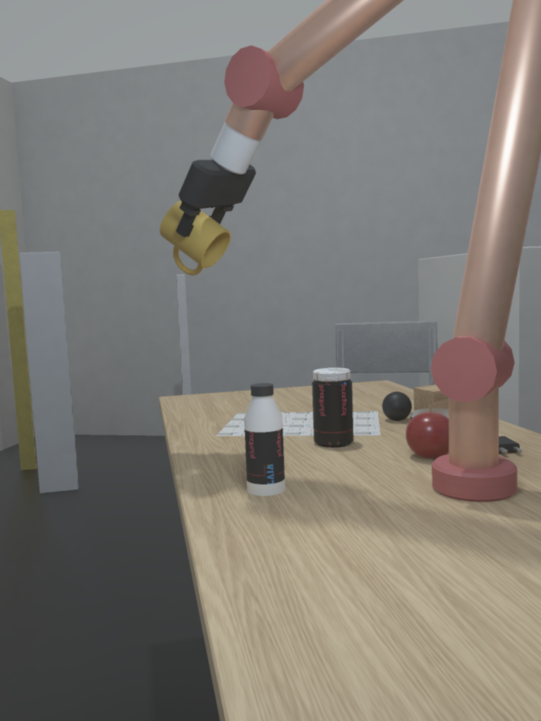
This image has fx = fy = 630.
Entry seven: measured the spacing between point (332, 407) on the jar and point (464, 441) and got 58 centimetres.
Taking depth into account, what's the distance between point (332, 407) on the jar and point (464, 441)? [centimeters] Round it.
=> 58 centimetres
